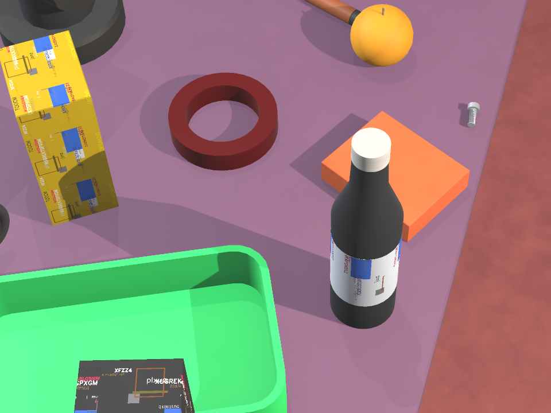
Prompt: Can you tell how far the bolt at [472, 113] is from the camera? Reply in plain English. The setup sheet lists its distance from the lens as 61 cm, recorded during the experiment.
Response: In camera coordinates, the bolt at [472, 113] has a depth of 61 cm.

